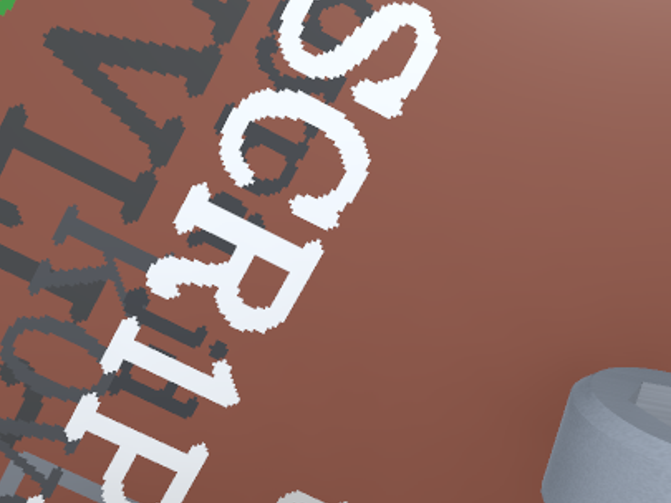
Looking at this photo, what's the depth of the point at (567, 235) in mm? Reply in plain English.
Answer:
Roughly 133 millimetres from the viewpoint.
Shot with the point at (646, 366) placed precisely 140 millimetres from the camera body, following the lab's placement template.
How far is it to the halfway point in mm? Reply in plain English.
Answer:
It works out to 70 millimetres.
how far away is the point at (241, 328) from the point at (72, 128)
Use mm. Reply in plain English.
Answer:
29 millimetres
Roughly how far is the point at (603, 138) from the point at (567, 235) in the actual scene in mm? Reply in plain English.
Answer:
It comes to 11 millimetres.
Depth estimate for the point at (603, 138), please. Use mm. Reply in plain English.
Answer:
The camera is 131 millimetres from the point at (603, 138).
